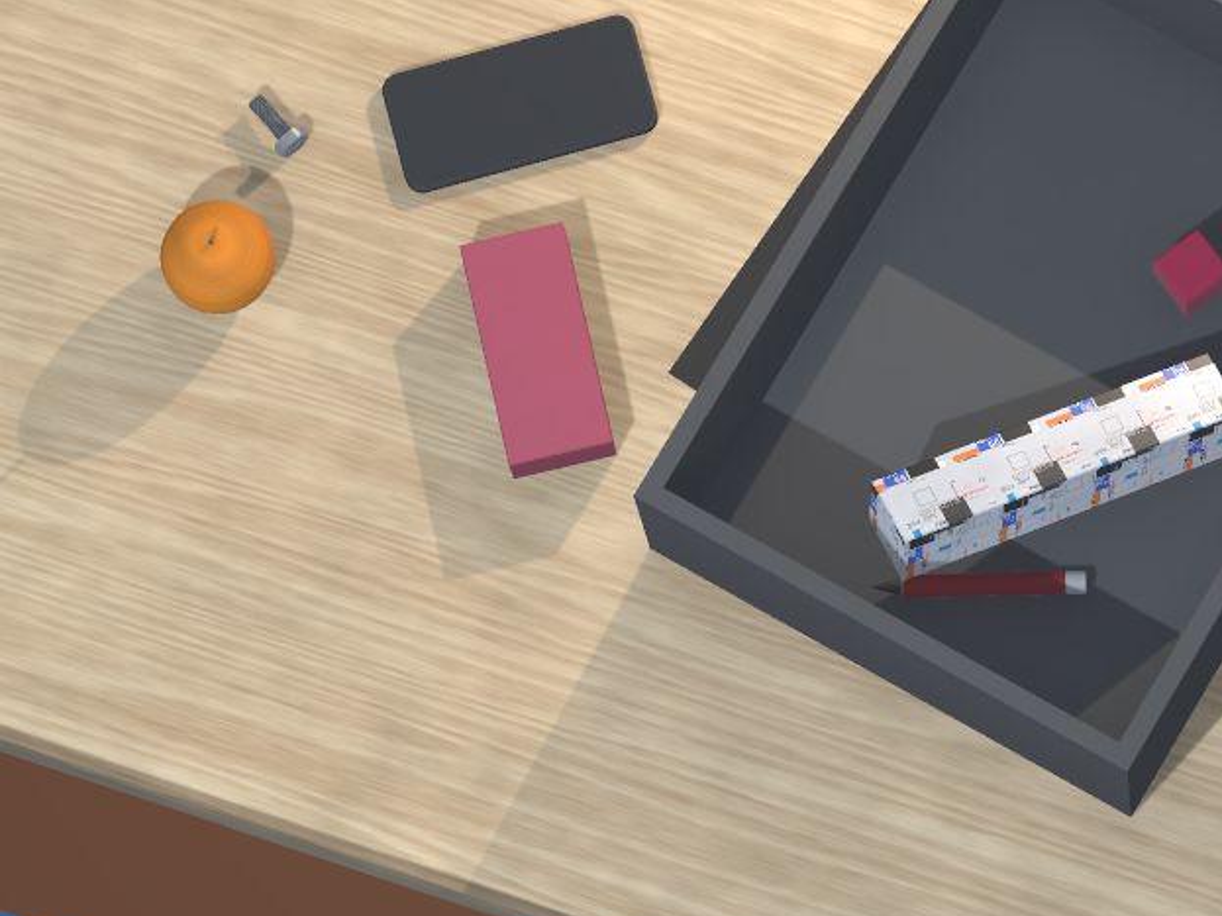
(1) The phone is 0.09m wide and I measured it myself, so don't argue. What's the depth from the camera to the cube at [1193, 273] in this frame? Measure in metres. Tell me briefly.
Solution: 5.92m.
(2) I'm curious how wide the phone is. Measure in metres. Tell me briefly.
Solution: 0.09m
